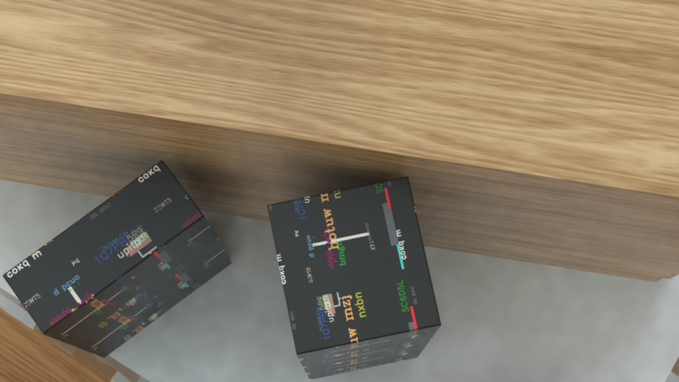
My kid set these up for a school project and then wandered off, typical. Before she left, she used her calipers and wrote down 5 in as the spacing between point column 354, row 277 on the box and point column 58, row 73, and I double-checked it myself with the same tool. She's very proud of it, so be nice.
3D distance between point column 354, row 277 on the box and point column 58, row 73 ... 5 in
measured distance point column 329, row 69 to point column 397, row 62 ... 1 in
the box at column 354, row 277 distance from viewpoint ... 18 in
